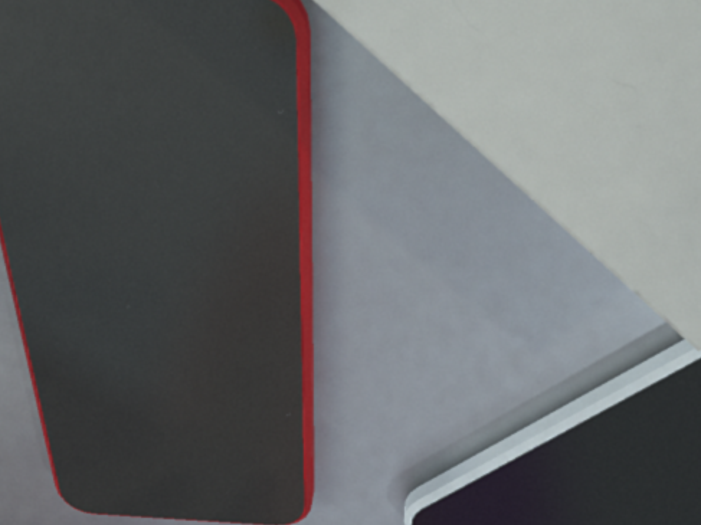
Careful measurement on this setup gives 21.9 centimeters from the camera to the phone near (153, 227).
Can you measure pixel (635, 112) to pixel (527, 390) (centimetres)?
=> It comes to 12 centimeters.
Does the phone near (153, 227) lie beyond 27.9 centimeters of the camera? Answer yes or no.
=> no
